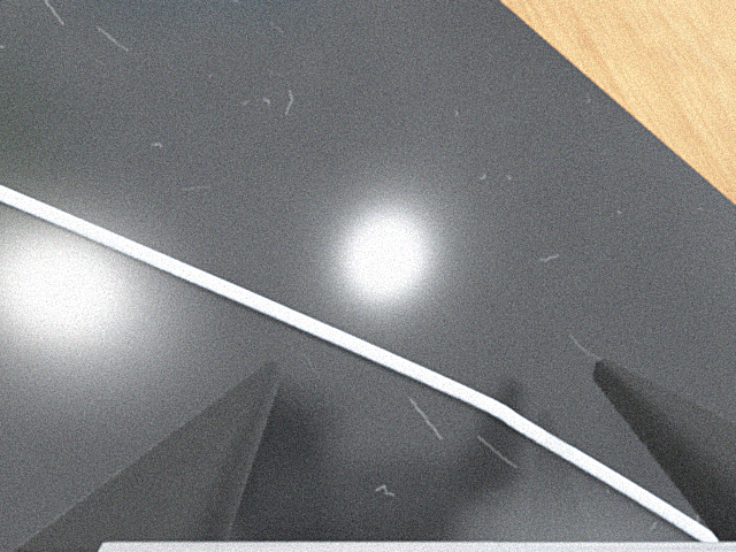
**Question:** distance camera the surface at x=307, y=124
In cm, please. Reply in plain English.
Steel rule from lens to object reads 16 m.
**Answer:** I think there's been a mix-up: it looks like 16.1 cm, not 16 m.

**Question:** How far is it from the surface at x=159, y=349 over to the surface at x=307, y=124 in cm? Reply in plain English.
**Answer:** Around 9.9 cm.

